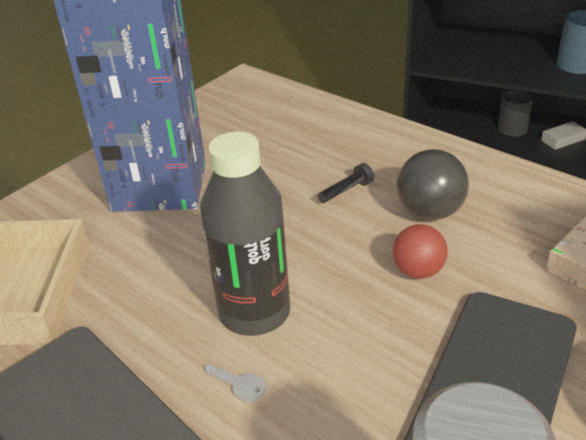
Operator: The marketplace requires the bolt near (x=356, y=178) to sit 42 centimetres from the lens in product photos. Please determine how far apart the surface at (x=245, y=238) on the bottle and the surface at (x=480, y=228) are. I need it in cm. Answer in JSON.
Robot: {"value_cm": 22.2}
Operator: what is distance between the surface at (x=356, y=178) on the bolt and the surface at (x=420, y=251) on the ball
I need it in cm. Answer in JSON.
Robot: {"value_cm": 12.7}
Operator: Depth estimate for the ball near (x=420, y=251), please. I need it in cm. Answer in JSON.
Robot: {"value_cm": 50.5}
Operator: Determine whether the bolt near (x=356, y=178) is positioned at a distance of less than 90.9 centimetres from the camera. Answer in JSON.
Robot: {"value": true}
